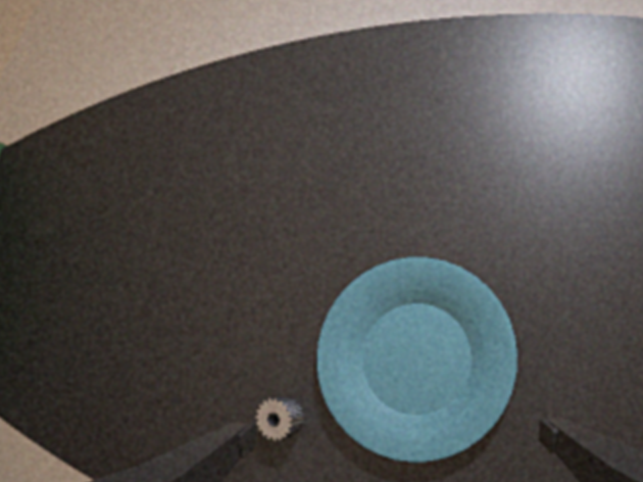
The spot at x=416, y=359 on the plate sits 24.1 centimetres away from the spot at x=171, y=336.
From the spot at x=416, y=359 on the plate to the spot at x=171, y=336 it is 24.1 centimetres.
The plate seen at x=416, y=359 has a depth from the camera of 29.1 centimetres.
